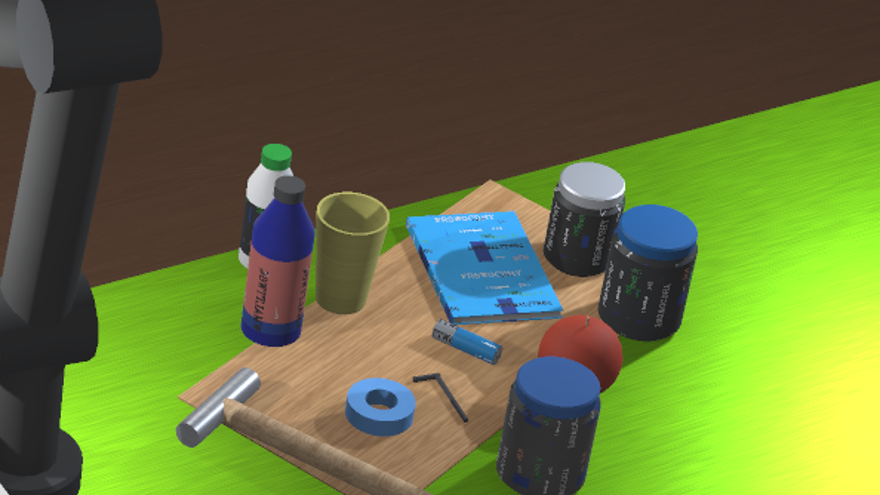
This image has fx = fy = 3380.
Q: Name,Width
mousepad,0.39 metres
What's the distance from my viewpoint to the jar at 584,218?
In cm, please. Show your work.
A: Physical size ≈ 11.6 cm
Endpoints: (574, 274), (596, 163)
Size in the image = √((596 − 574)² + (274 − 163)²) = 113 px
Distance = focal length × physical size ÷ size in the image = 3380 × 11.6 ÷ 113 = 347.0 cm
